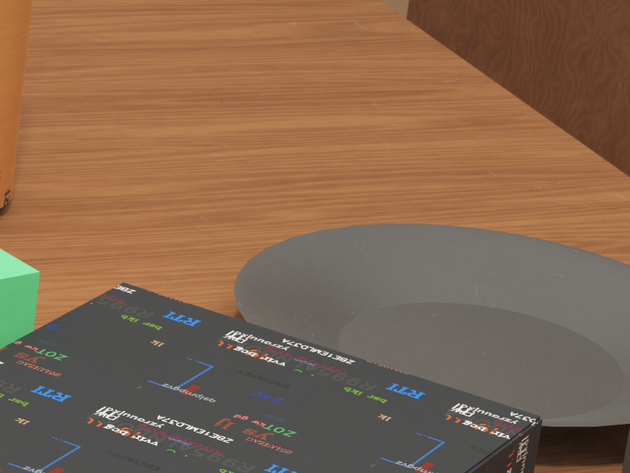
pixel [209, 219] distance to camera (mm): 1435
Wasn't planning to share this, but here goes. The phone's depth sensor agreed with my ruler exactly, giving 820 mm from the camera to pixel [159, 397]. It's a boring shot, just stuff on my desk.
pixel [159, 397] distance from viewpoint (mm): 820
